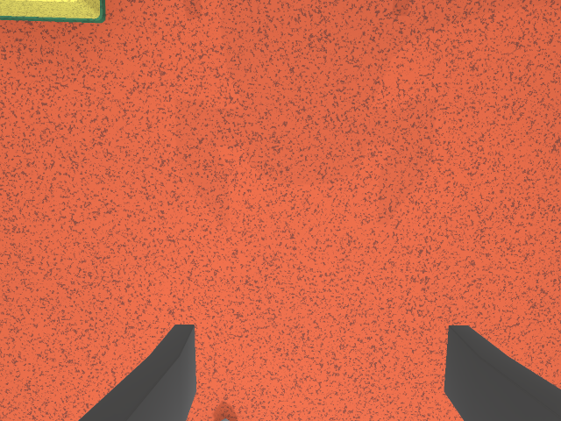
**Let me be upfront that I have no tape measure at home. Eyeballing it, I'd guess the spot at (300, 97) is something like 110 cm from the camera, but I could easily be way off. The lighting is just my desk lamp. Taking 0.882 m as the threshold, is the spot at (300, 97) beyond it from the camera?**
no

